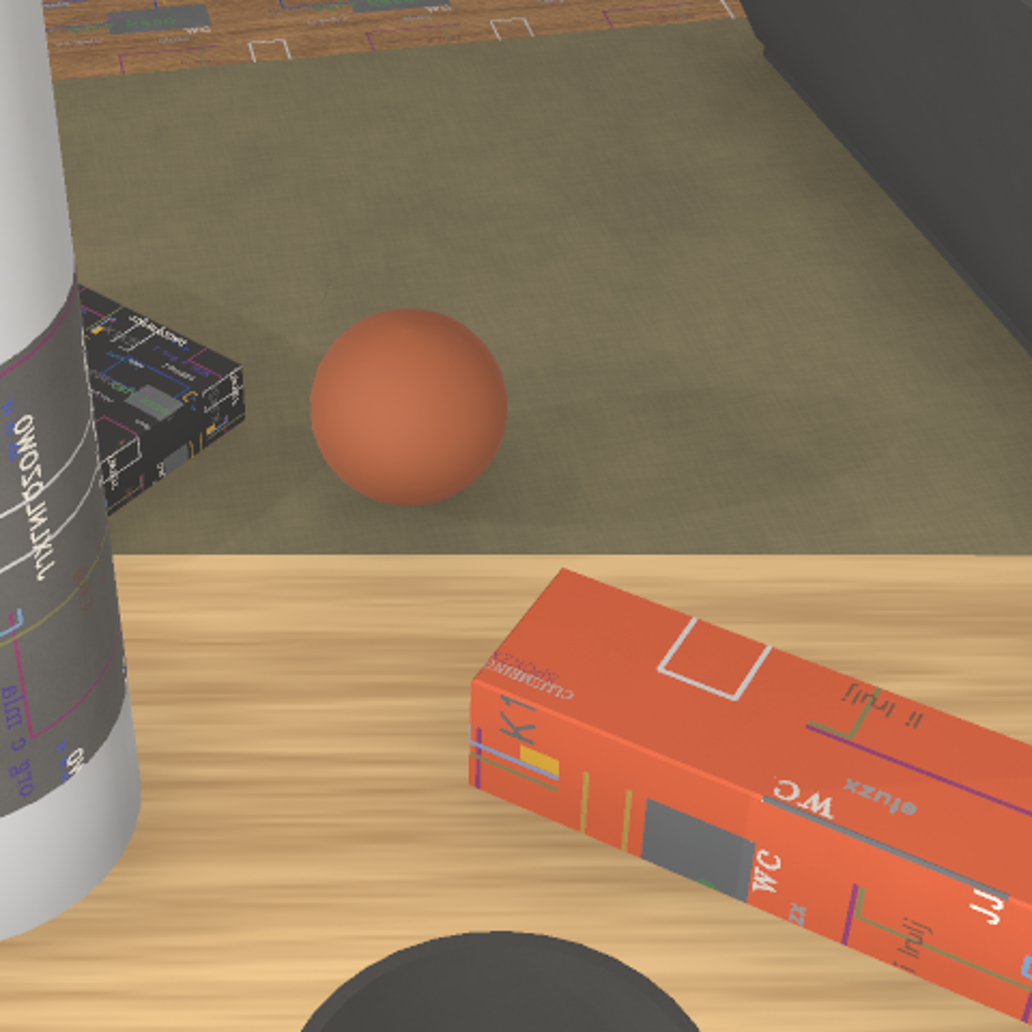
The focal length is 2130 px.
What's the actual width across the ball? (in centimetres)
5 centimetres.
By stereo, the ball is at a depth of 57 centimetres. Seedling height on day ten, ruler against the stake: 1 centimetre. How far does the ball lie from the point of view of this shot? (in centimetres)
57 centimetres.
